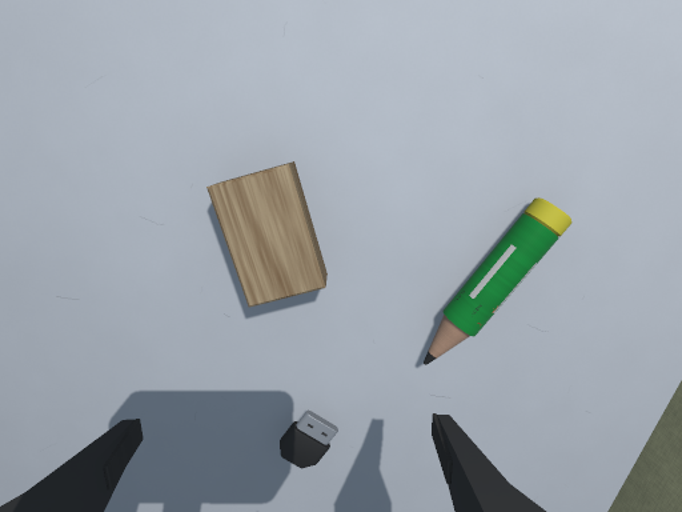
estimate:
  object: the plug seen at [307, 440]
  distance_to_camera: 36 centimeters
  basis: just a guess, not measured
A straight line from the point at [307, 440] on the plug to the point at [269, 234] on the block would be 10.5 centimeters long.
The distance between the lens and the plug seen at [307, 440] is 20.5 centimeters.
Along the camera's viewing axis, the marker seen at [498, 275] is 17.4 centimeters out.
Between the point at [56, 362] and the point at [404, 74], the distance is 20.3 centimeters.
